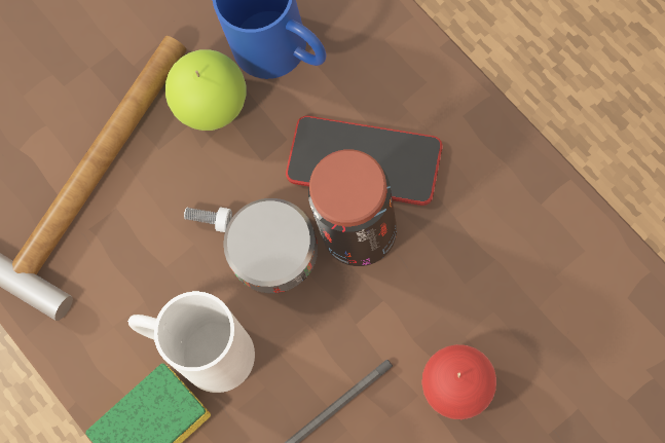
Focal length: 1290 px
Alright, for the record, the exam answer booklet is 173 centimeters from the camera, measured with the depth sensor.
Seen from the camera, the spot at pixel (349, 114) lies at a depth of 126 centimeters.
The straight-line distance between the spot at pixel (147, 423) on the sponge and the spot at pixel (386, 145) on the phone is 34 centimeters.
